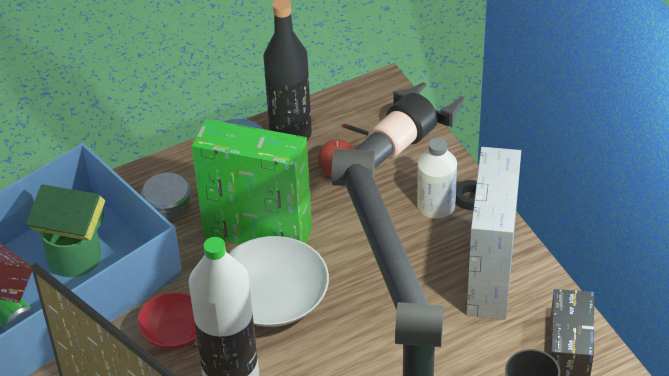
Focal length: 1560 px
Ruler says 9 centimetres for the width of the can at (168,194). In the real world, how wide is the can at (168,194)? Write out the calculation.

Actual size ≈ 9.0 cm (as stated)
There's nothing to calculate: the width is 9.0 cm.
